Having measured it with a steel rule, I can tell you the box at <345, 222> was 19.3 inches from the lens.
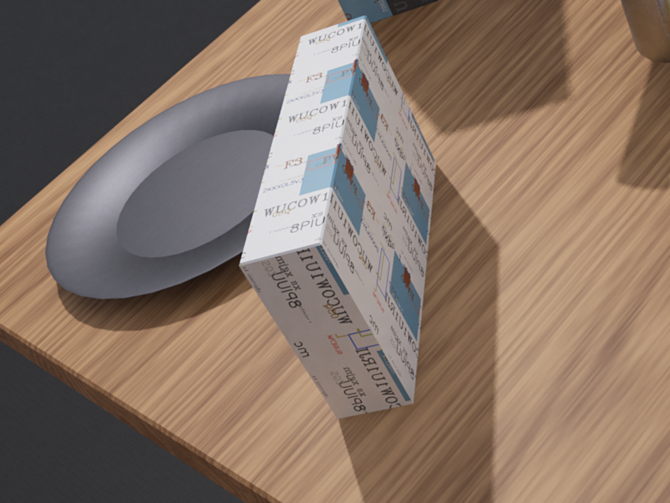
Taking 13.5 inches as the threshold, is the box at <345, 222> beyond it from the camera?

yes

